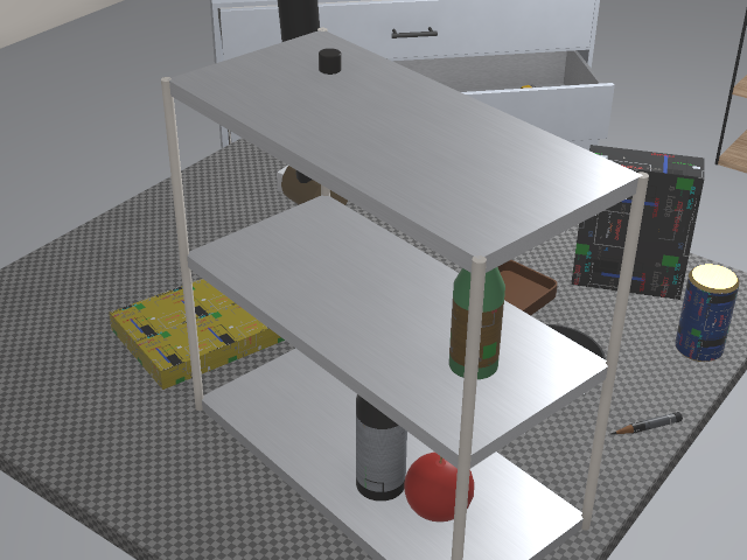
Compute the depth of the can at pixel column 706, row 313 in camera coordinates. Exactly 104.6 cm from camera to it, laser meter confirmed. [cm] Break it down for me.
Depth ~ 104.6 cm (as stated)
So the depth is 104.6 cm.
